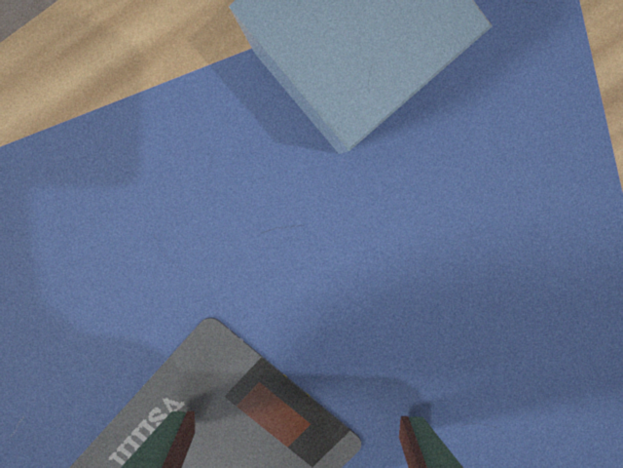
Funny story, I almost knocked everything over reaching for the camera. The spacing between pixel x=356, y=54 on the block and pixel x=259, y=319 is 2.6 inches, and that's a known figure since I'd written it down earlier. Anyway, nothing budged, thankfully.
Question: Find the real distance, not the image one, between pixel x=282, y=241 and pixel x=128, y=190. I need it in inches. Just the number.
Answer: 1.5

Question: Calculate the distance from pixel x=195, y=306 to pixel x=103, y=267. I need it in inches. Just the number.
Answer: 1

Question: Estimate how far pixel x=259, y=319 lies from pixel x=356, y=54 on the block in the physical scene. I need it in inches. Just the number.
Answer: 2.6

